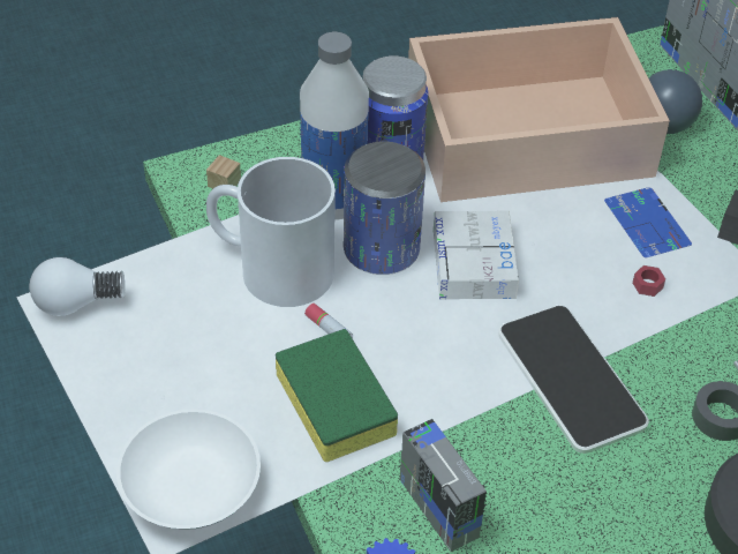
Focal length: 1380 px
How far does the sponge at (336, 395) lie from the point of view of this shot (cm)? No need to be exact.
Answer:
About 117 cm
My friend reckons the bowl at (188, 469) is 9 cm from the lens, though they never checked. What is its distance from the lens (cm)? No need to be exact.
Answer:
About 115 cm
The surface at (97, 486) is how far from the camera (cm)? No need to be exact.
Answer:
About 204 cm
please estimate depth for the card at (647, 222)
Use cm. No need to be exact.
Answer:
About 136 cm
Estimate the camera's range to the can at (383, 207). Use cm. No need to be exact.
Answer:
About 124 cm
